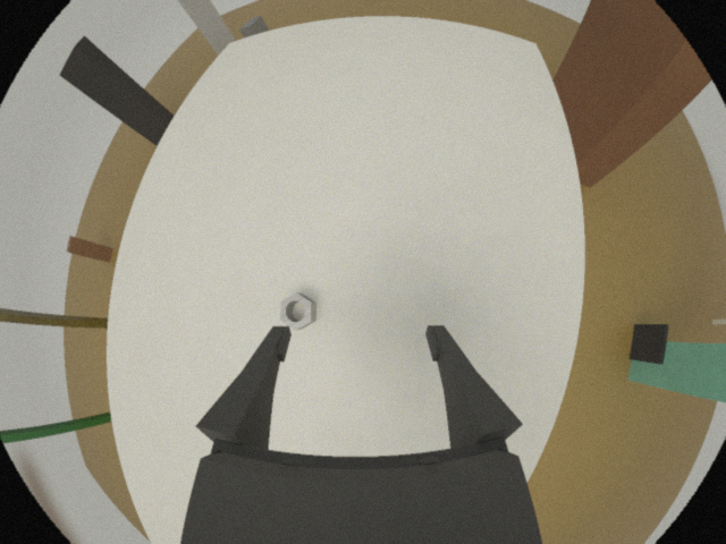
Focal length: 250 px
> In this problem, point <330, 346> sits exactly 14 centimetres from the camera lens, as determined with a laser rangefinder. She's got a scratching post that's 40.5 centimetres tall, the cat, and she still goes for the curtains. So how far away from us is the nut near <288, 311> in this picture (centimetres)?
14.1
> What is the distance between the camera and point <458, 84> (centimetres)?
15.7
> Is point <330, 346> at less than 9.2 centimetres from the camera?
No
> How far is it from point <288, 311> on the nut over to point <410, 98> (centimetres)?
18.1
